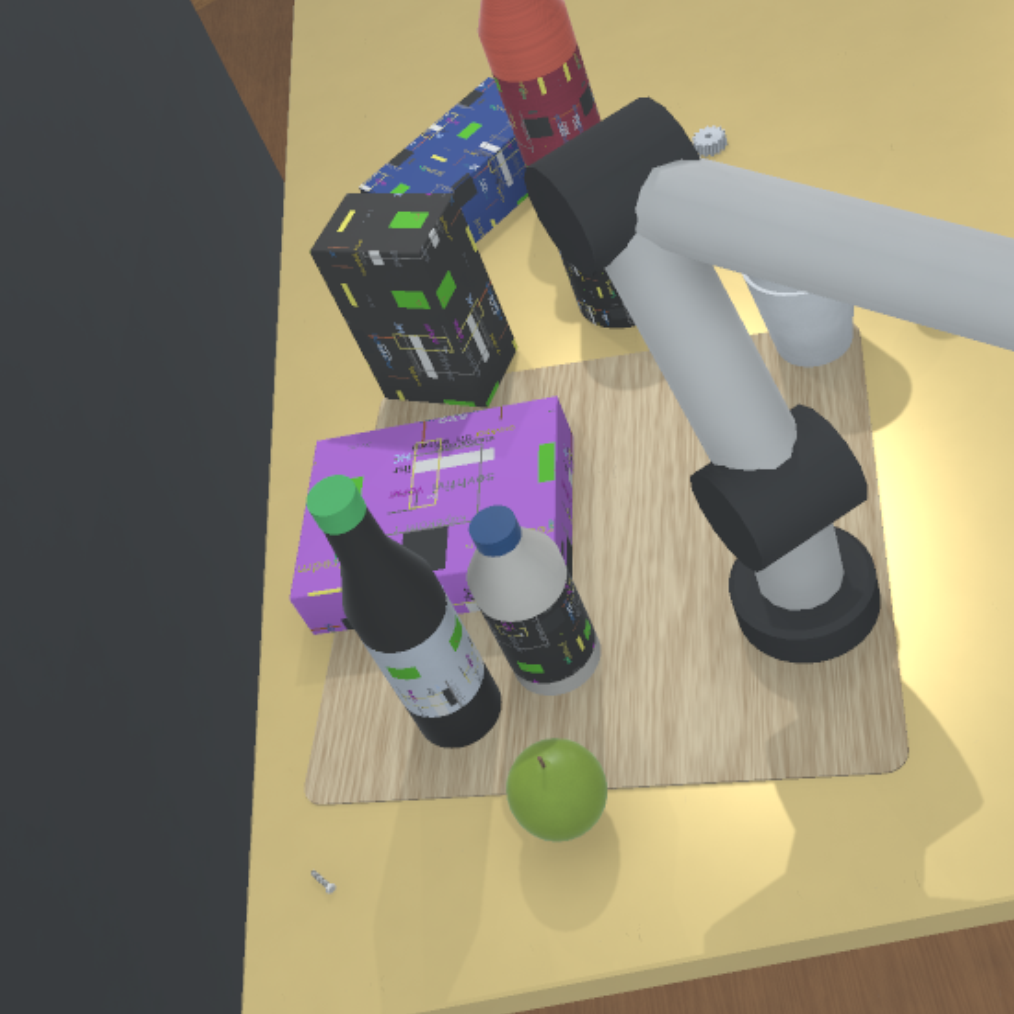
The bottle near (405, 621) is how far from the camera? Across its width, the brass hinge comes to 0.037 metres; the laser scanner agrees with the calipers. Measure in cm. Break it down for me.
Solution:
Actual size ~ 5.6 cm
Endpoints: (360, 635), (439, 585)
Apparent size = sqrt((439 - 360)**2 + (635 - 585)**2) = 93 px
Focal length ~ 1400 px
Distance from the camera = focal length * actual size / apparent size = 1400 * 5.6 / 93 = 84.3 cm
